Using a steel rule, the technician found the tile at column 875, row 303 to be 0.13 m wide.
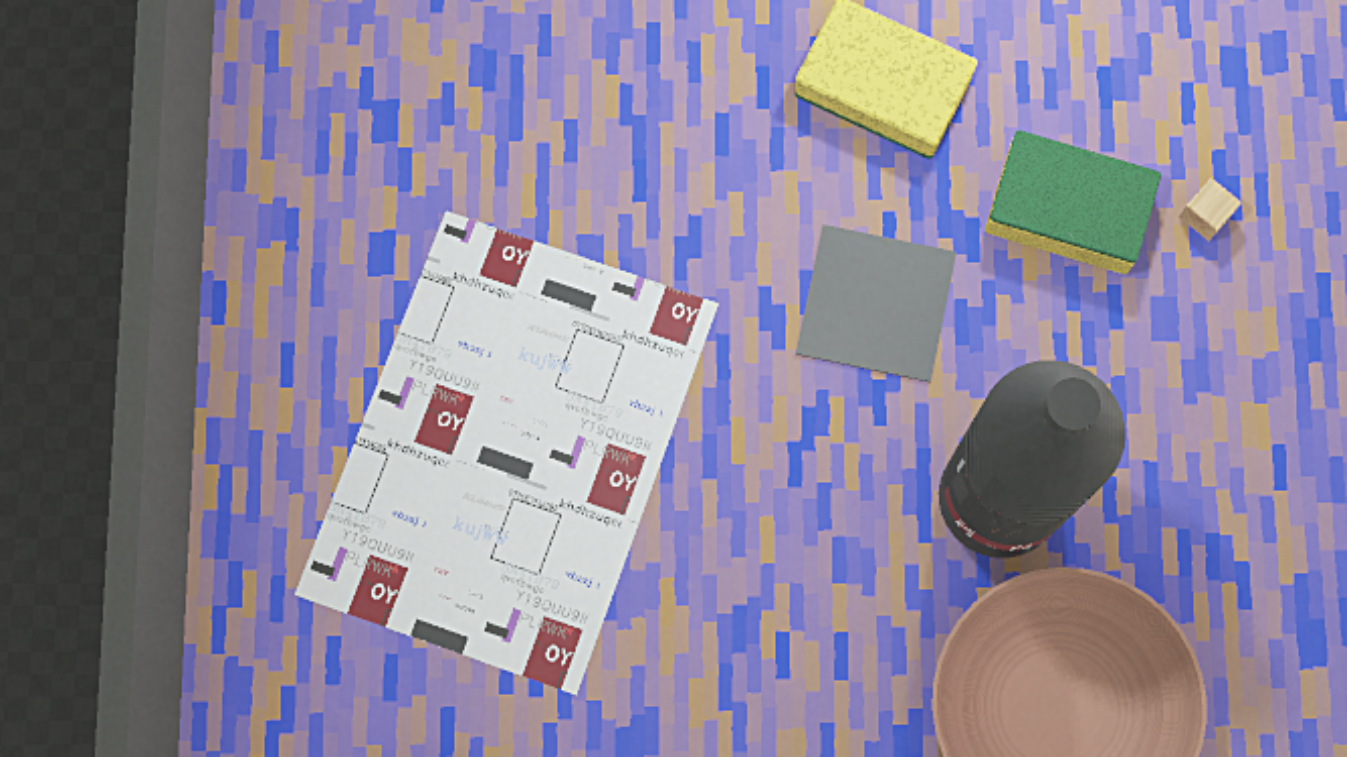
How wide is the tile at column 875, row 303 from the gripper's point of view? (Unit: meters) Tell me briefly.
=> Edge to edge, the tile at column 875, row 303 spans 0.13 m.
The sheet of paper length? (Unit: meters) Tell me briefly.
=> Along its longest axis, the sheet of paper measures 0.4 m.
